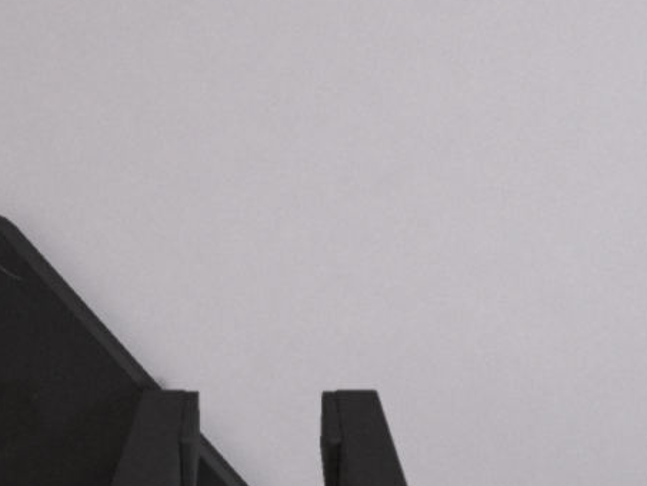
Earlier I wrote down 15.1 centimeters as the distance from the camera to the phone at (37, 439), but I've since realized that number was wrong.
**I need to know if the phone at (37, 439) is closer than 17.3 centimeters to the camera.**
nope

